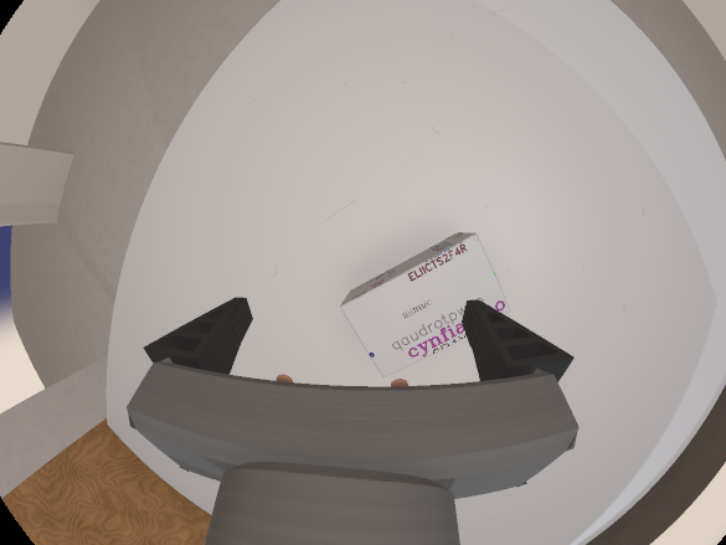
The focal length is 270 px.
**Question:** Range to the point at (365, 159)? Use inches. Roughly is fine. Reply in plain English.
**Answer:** 8 inches or so.

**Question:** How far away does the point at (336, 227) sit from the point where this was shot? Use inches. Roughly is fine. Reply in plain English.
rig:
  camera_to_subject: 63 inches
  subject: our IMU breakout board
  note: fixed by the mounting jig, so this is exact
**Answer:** About 9 inches from the camera.

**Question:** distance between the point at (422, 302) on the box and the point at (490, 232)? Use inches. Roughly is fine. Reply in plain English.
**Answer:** The distance is about 4 inches.

